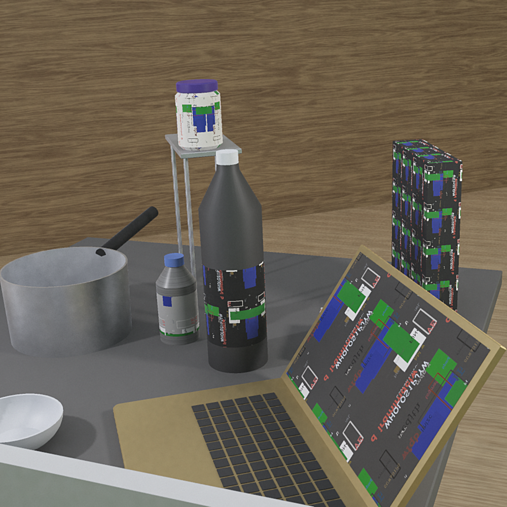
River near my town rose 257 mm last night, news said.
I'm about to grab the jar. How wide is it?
67 mm, roughly.
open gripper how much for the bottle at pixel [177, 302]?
Maybe 60 mm.
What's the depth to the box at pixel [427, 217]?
About 1197 mm.
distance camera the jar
1216 mm from the camera.
